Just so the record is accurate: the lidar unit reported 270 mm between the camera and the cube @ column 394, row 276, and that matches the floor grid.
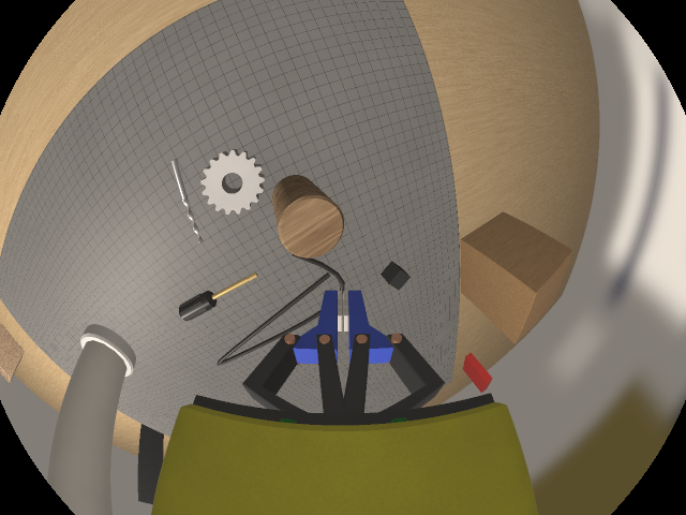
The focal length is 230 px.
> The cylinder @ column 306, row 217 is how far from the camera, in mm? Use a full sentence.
The cylinder @ column 306, row 217 sits 136 mm from the camera.
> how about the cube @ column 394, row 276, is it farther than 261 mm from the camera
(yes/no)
yes
